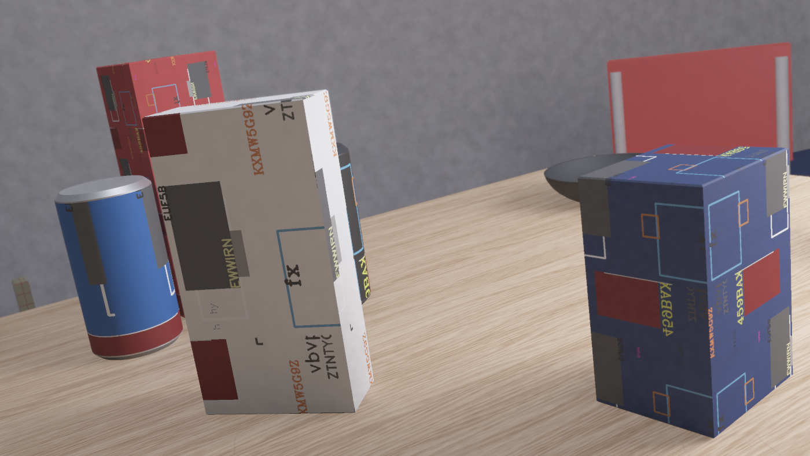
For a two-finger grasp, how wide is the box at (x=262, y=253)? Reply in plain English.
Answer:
It's about 3.9 inches across.
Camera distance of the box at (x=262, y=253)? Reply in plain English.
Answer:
I'd estimate 17.2 inches.
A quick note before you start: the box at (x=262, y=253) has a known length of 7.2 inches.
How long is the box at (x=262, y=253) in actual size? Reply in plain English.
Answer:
Based on your figure, 7.2 inches.
